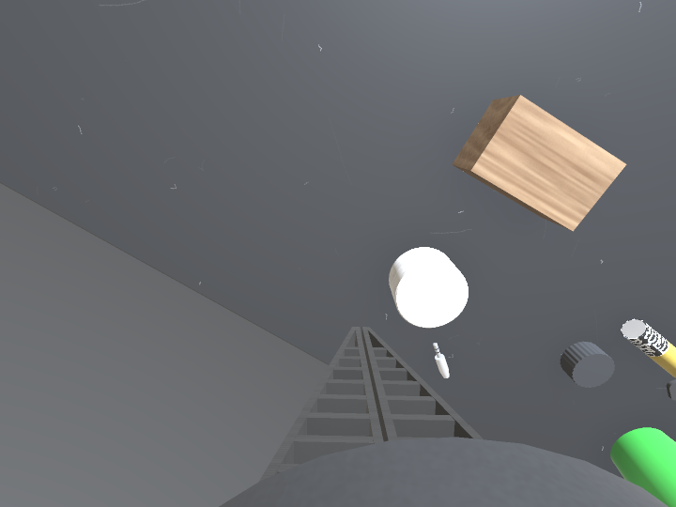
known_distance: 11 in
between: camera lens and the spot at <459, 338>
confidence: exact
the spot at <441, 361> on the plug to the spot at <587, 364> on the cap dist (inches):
4.3
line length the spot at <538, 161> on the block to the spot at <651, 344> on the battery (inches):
7.1
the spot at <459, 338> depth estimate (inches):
11
